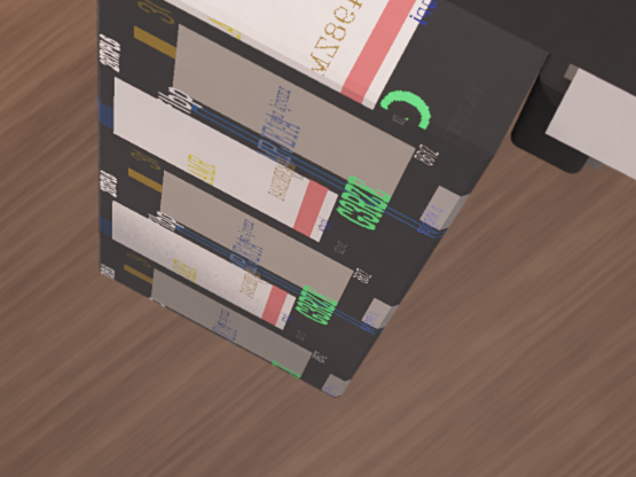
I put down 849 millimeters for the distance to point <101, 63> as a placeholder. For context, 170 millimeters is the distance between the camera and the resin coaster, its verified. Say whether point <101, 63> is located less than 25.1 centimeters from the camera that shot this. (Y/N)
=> N.
